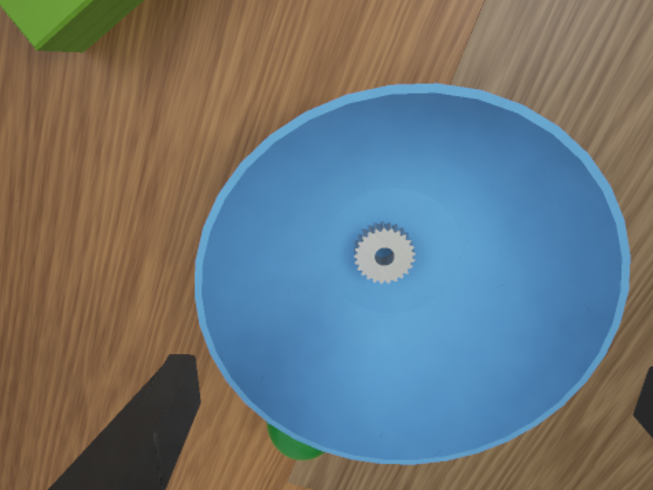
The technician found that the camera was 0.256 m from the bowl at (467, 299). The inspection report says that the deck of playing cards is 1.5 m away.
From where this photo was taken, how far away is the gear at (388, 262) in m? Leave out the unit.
0.243
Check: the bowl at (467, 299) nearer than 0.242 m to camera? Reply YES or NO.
NO
